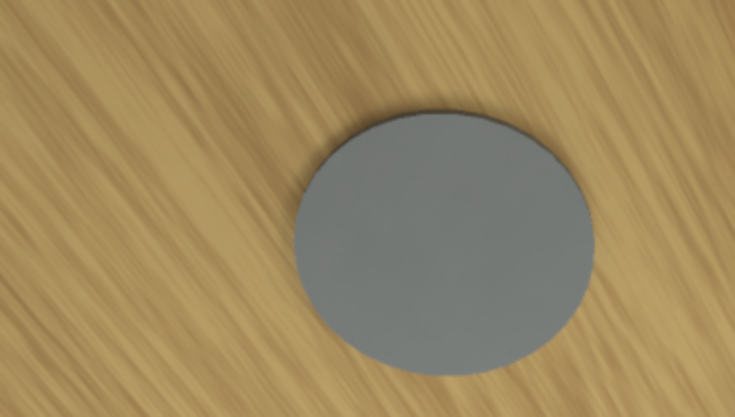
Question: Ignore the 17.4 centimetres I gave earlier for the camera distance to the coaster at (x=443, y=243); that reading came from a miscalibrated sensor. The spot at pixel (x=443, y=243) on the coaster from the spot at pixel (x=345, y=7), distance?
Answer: 8.8 centimetres.

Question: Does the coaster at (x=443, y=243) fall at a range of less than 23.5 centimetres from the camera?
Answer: Nope.

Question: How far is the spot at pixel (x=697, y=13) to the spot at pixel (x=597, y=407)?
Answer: 15.6 centimetres.

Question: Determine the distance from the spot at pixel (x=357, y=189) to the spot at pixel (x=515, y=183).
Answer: 5.3 centimetres.

